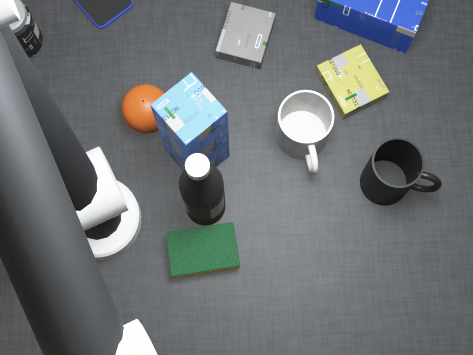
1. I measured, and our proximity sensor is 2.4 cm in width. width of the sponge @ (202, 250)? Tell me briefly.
About 6.8 cm across.
